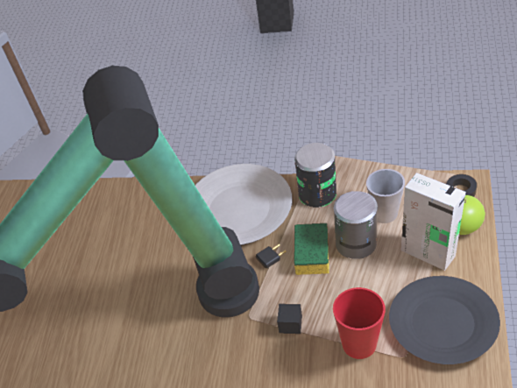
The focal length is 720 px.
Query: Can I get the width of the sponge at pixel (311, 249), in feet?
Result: 0.2 feet
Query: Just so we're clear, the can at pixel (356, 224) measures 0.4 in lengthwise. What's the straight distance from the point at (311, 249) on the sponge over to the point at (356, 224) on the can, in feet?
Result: 0.3 feet
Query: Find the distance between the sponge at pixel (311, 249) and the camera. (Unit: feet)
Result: 4.3 feet
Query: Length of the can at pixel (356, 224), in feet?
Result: Roughly 0.4 feet. The 0.4 in figure must have the wrong number or unit.
